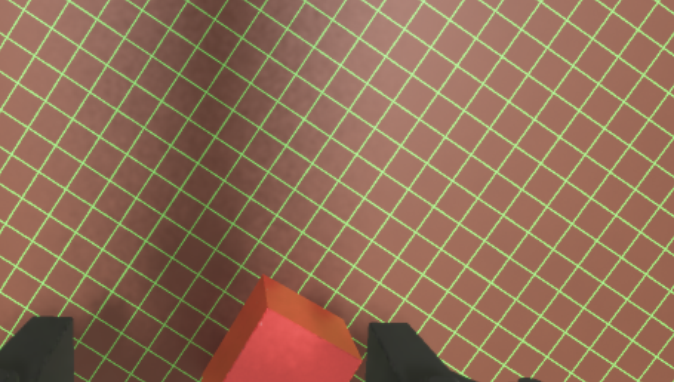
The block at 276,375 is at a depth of 184 millimeters.
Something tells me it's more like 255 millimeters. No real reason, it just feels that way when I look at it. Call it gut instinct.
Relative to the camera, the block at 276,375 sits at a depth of 184 millimeters.
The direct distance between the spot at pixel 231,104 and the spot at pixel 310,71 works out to 29 millimeters.
